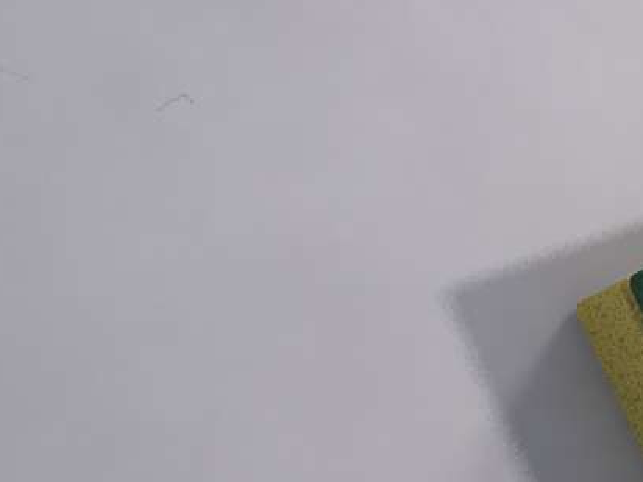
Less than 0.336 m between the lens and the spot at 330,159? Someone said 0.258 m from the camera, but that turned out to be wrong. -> yes
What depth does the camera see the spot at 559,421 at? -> 0.221 m
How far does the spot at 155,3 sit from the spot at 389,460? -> 0.121 m
